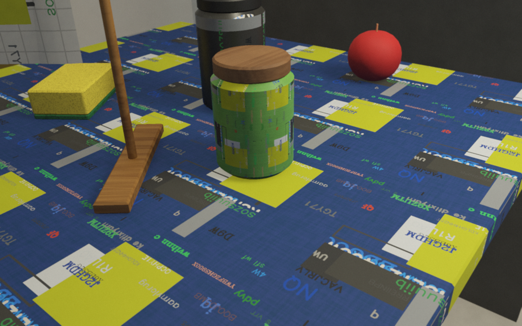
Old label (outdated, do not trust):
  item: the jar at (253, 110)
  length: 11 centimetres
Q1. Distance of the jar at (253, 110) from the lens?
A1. ~40.4 centimetres

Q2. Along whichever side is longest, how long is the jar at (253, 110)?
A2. ~12.4 centimetres

